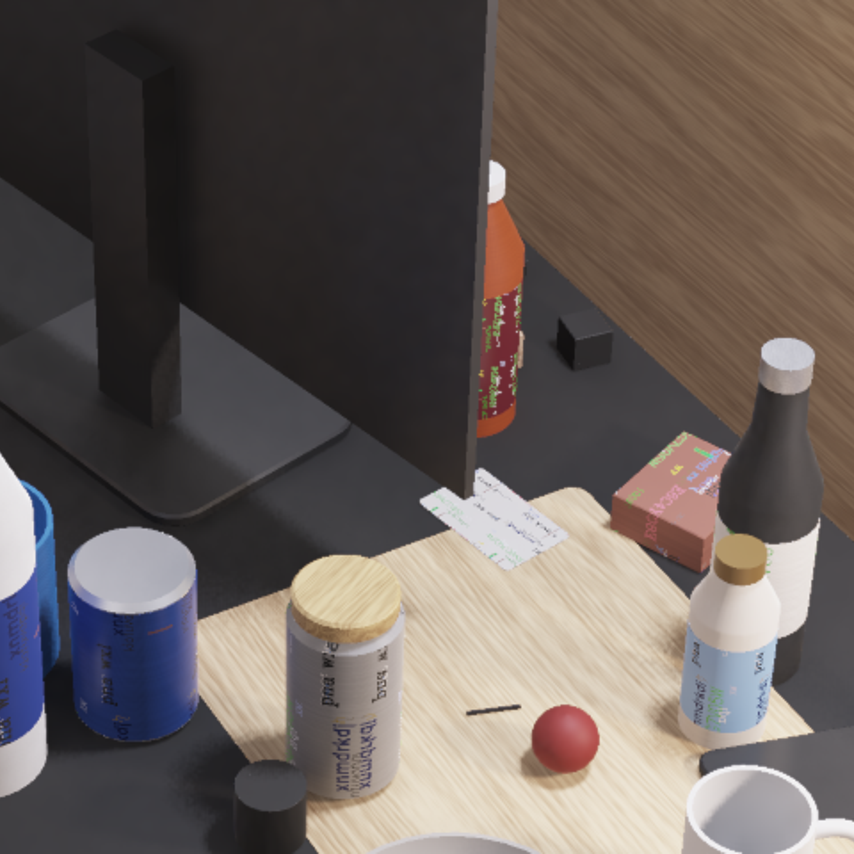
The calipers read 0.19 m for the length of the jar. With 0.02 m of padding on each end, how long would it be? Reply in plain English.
Going by the figure you gave, it's 0.23 m.

